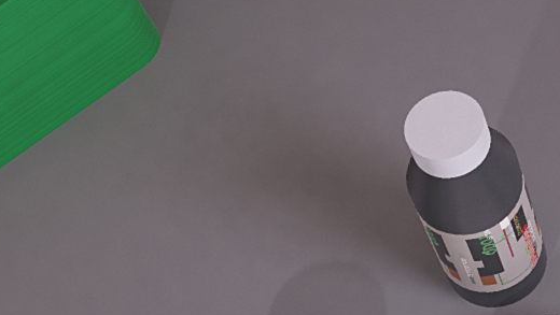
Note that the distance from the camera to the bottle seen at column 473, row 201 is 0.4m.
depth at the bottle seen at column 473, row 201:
0.4m.
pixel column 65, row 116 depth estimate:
0.55m.
